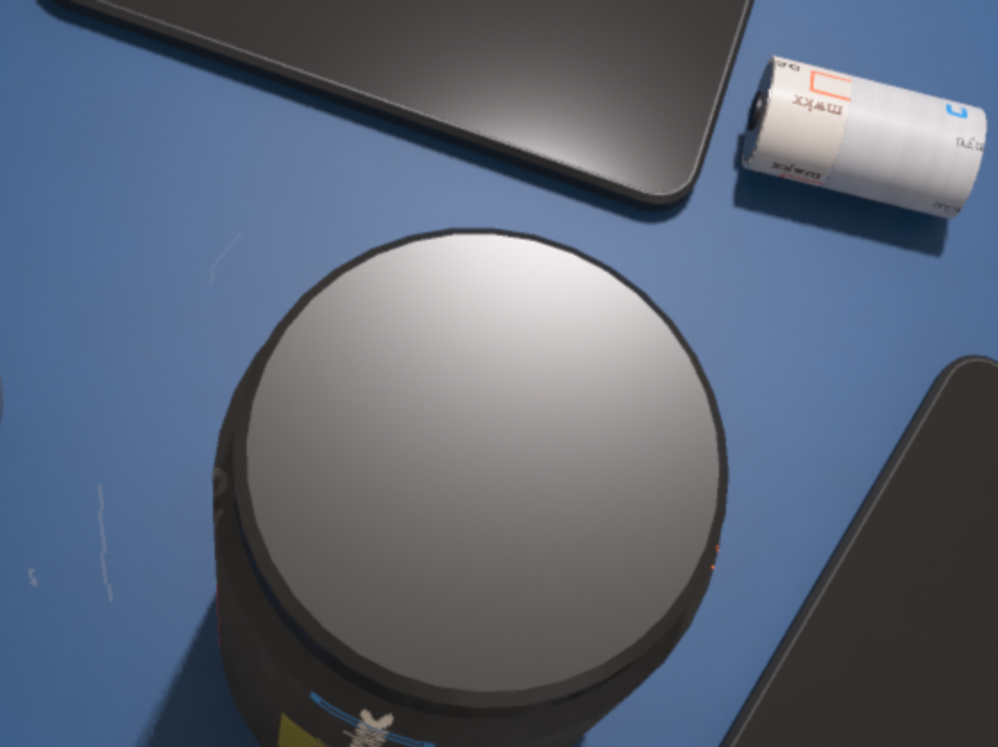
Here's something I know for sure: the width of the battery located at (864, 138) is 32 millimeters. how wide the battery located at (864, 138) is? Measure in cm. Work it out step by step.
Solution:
Actual span ≈ 3.2 cm (as stated)
There's nothing to calculate: the width is 3.2 cm.
